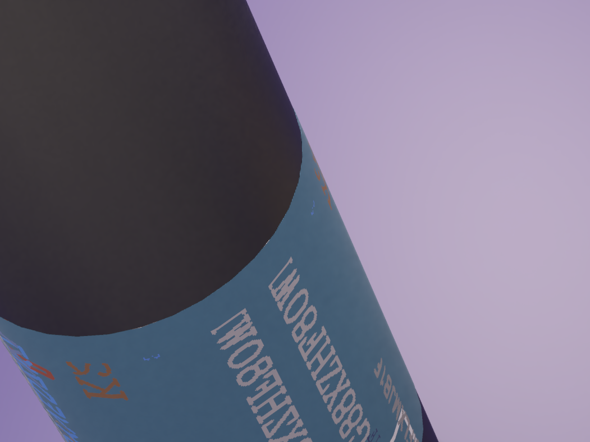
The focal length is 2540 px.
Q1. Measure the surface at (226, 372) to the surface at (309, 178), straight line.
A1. 4.9 cm.

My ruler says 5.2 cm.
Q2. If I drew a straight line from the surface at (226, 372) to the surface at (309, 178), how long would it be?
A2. 5.2 cm.

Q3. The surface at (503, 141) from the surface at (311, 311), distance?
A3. 21 cm.

